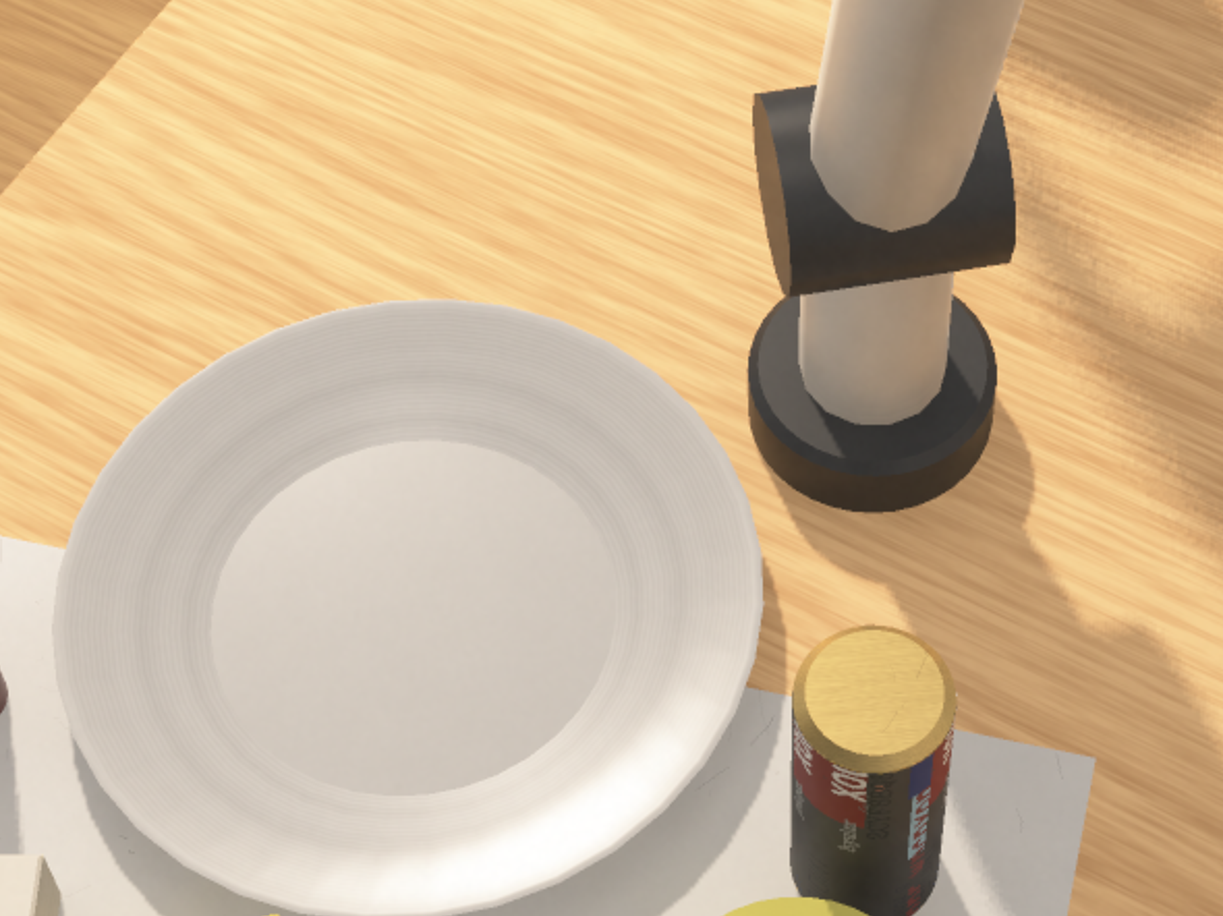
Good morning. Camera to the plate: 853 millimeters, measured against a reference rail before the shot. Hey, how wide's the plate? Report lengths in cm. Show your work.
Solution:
Distance from the camera = 85.3 cm (from the question)
Endpoints: (69, 718), (747, 502)
Apparent size = √((747 − 69)² + (718 − 502)²) = 712 px
Focal length ≈ 3040 px
True size = distance from the camera × apparent size / focal length = 85.3 × 712 / 3040 = 20.0 cm
